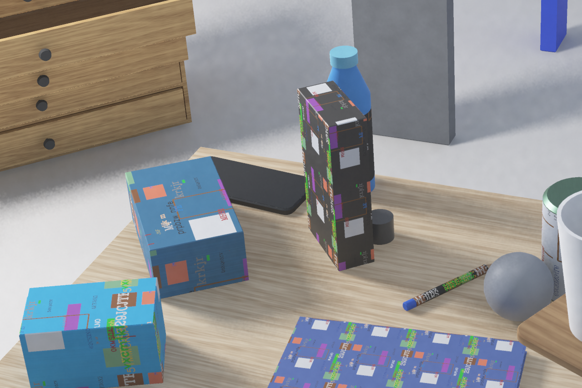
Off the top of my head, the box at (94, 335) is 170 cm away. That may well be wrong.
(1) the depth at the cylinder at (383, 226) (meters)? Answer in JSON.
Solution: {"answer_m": 1.46}
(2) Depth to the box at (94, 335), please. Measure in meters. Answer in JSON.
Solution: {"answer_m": 1.27}
